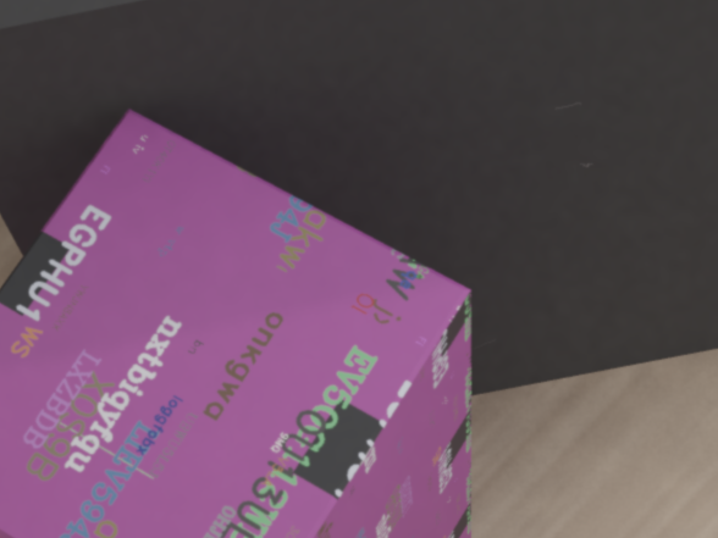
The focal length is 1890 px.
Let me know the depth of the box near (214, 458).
Looks like 30.2 cm.
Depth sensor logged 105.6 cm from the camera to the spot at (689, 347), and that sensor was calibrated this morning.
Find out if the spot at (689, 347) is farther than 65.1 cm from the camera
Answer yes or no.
yes
